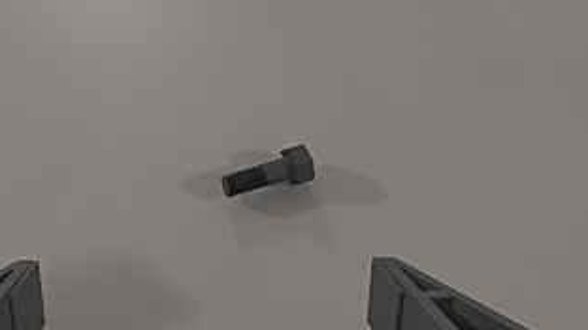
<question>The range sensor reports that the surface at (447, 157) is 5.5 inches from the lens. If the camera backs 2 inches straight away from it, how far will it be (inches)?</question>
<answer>7.5 inches</answer>
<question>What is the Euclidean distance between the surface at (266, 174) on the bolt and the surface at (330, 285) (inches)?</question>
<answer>~1.1 inches</answer>
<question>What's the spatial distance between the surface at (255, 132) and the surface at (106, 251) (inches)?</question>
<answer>~2 inches</answer>
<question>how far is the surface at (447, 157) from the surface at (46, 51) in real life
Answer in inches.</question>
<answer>~4.6 inches</answer>
